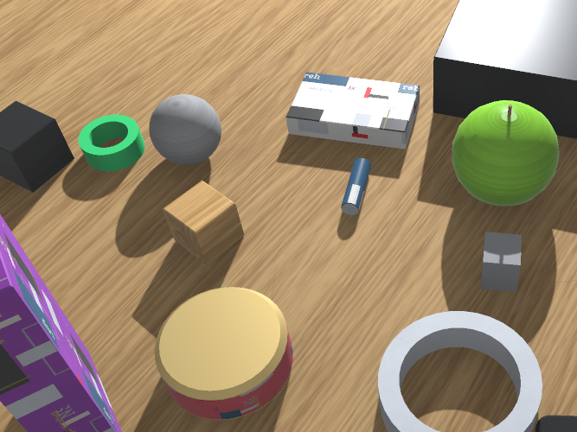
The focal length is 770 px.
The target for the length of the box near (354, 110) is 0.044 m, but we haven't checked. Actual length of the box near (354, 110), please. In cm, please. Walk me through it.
Distance ≈ 65.1 cm
Edge pixels: (293, 101), (415, 117)
Apparent size = sqrt((415 - 293)^2 + (117 - 101)^2) = 123 px
True size = distance * apparent size / focal length = 65.1 * 123 / 770 = 10.4 cm
